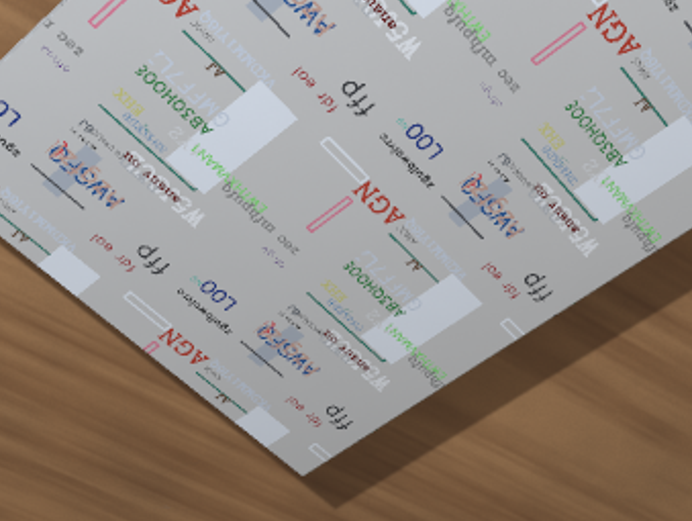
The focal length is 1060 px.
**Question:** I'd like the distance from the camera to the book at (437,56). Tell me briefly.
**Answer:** Depth: 0.239 m.

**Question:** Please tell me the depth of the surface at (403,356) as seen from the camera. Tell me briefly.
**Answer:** Depth: 0.288 m.

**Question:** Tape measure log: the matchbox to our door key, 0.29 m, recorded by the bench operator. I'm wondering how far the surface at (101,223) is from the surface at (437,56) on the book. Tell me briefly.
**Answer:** Roughly 0.095 m.

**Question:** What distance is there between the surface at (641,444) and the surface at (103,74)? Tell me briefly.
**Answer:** roughly 0.191 m

